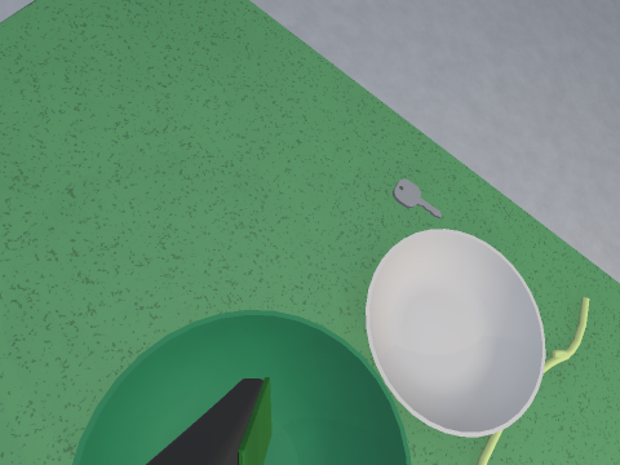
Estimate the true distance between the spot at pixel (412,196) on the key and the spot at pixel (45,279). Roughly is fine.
0.28 meters.

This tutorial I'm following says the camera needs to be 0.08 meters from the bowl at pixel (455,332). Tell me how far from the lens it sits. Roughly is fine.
0.4 meters.

